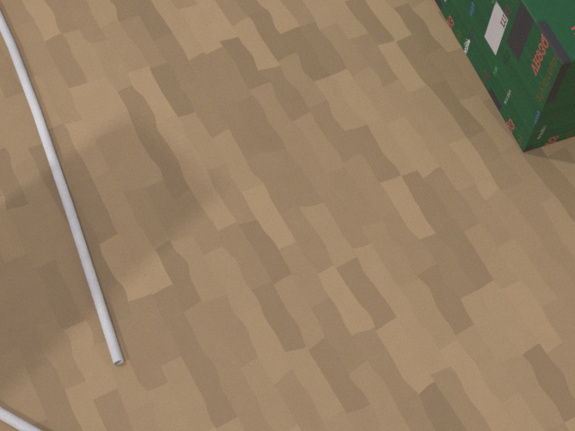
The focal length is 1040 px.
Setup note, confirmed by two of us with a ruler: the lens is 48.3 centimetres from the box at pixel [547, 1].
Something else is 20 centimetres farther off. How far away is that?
68.3 centimetres
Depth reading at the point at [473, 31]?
54.2 centimetres
